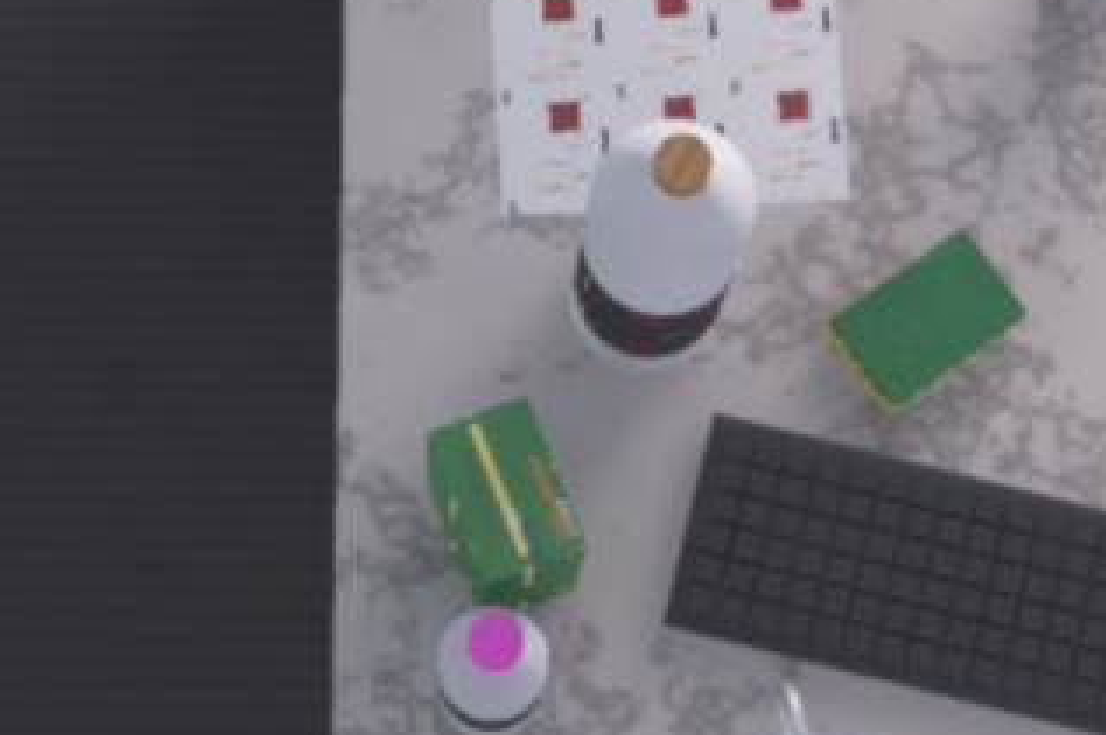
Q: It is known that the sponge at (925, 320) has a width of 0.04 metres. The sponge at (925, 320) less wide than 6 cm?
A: yes
